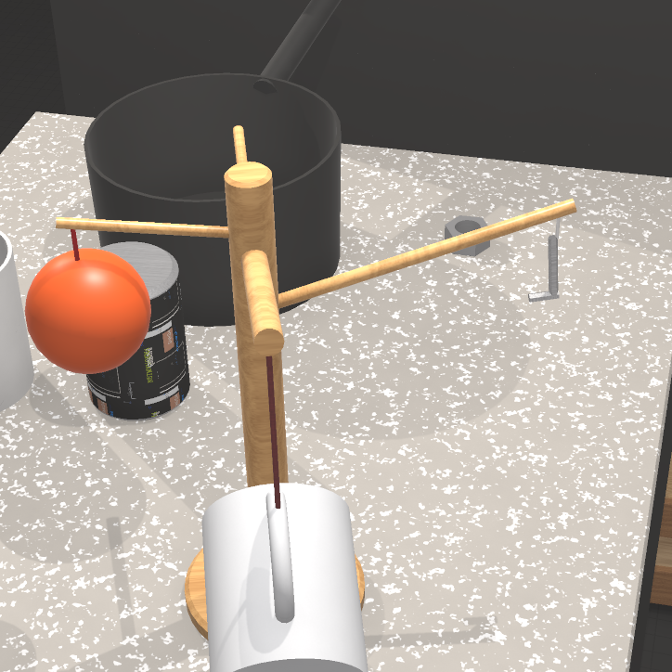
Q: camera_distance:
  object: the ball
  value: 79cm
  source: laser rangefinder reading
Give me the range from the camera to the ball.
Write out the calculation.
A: Depth = 79.0 cm (given)
There's nothing to calculate: the depth is 79.0 cm.
